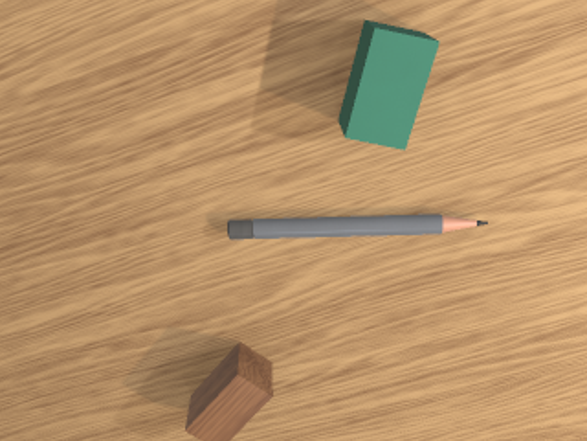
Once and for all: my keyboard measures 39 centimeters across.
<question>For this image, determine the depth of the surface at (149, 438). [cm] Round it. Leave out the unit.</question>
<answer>40</answer>
